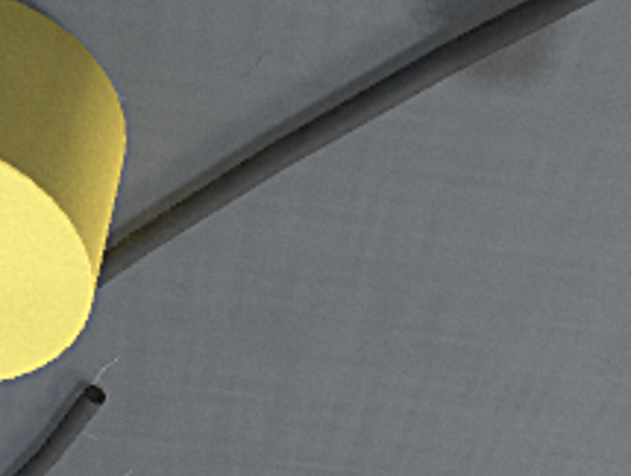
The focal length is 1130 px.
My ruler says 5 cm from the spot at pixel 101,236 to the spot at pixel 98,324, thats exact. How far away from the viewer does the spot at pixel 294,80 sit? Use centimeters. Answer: 16.7 cm.
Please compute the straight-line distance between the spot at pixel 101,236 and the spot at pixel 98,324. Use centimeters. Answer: 5 cm.
